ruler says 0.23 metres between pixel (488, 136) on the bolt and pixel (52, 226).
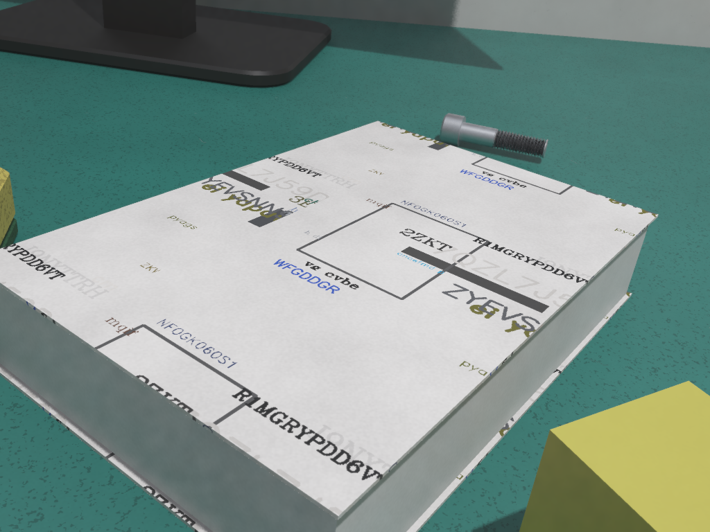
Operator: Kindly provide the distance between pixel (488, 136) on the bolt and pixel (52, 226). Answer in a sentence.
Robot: I'll go with the given 0.23 metres.
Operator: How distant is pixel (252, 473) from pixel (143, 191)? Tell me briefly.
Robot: Straight line: 0.203 metres.
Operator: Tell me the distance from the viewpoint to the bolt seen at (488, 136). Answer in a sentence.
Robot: That's 0.399 metres.
